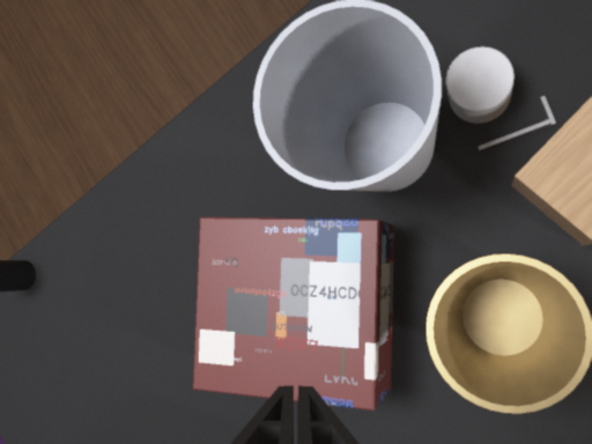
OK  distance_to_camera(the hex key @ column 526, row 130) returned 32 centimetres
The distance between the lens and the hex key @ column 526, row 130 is 32 centimetres.
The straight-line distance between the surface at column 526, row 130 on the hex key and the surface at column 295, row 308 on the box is 16 centimetres.
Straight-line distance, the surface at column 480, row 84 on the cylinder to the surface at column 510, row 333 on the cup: 14 centimetres.
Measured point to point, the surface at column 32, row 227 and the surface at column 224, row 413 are 103 centimetres apart.
